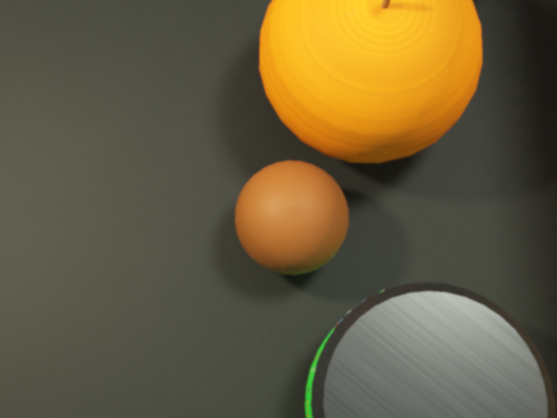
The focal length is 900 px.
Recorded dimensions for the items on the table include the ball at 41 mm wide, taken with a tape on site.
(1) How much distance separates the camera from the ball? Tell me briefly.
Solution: It's 315 mm away.
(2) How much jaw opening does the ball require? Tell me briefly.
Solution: 41 mm
